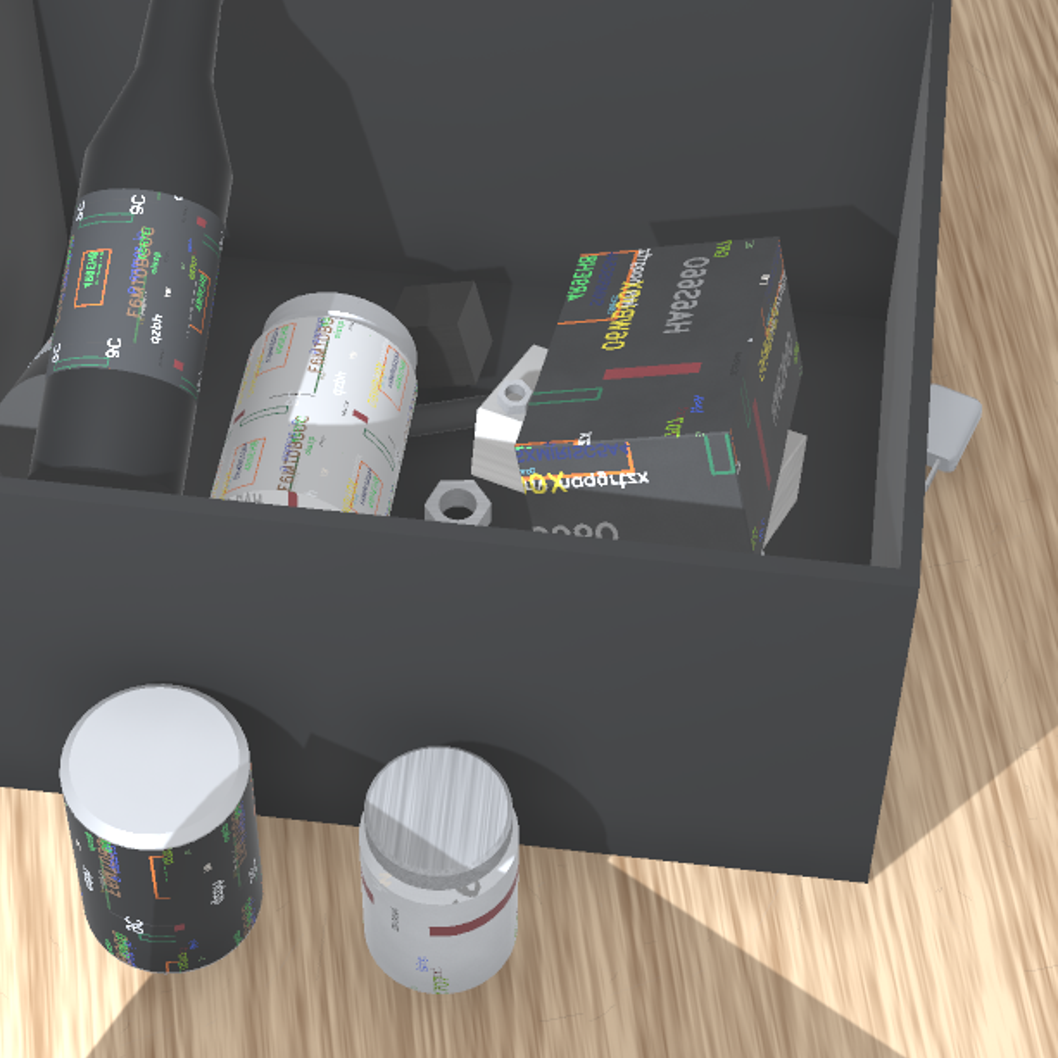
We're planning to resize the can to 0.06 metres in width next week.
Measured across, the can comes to 0.07 metres.
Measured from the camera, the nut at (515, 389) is 1.48 metres away.
